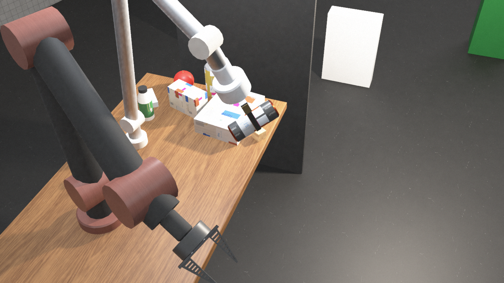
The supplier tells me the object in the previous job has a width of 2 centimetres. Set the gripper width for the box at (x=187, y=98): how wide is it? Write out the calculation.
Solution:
Depth ≈ 177.3 cm
Opposite edges: (168, 89), (204, 107)
Span in the image = √((204 − 168)² + (107 − 89)²) = 40 px
Focal length ≈ 520 px
Real span = depth × span in the image ÷ focal length = 177.3 × 40 ÷ 520 = 13.6 cm
